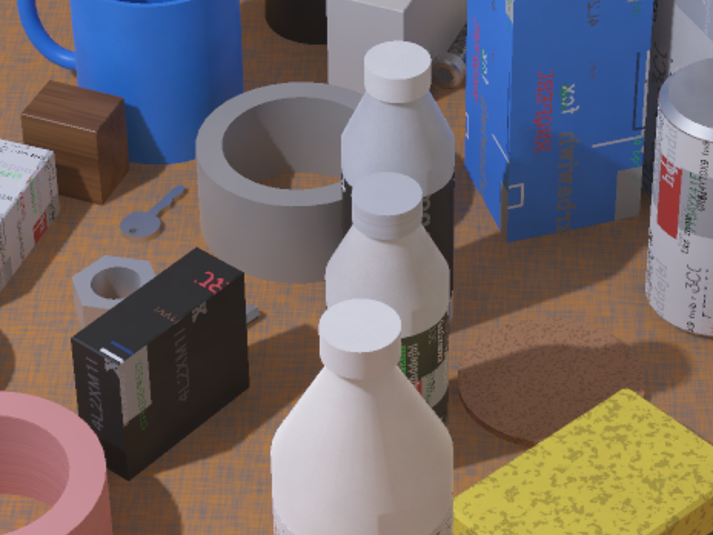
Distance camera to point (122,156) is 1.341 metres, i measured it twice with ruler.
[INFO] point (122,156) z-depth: 1.341 metres
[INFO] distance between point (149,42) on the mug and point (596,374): 0.271 metres
